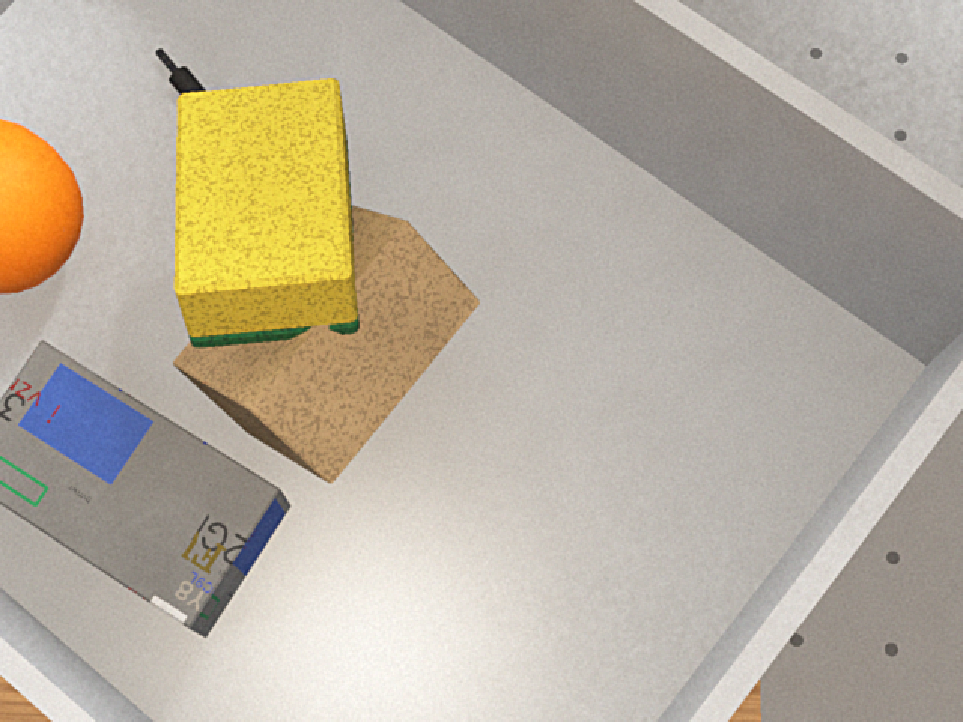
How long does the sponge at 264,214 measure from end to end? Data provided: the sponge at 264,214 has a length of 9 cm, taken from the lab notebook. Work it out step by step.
True size = 9.0 cm (your figure)
There's nothing to calculate: the length is 9.0 cm.
